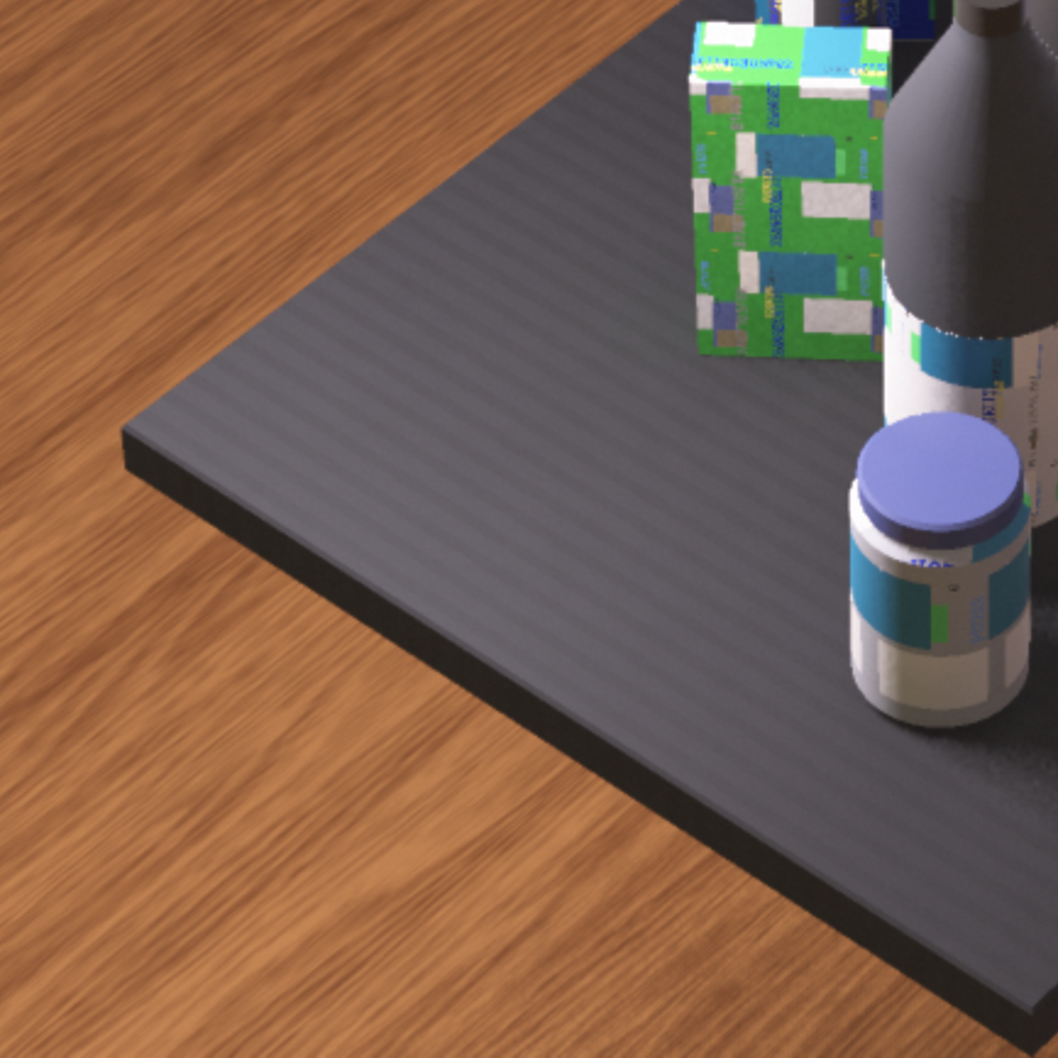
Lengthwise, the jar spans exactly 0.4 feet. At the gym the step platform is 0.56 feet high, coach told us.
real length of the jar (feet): 0.4
